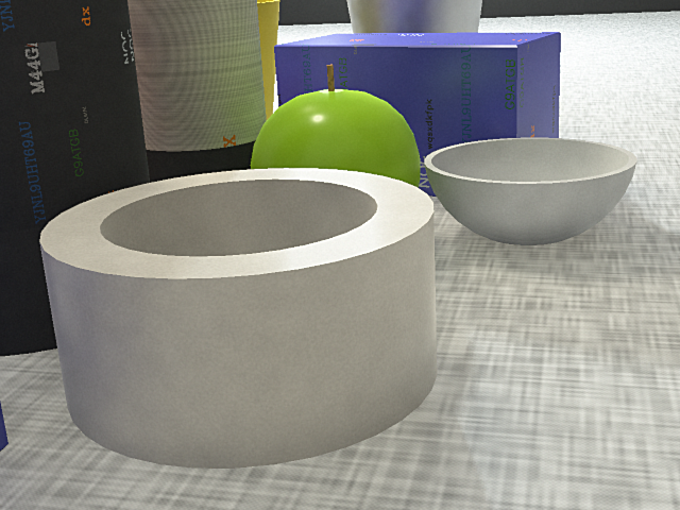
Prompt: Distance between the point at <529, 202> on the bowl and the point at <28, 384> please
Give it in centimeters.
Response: 18 cm

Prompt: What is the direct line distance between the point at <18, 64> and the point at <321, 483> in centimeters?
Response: 15 cm

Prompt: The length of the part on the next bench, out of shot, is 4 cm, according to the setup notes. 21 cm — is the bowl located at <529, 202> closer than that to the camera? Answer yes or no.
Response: No

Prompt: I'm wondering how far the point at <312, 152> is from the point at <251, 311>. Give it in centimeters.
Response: 14 cm

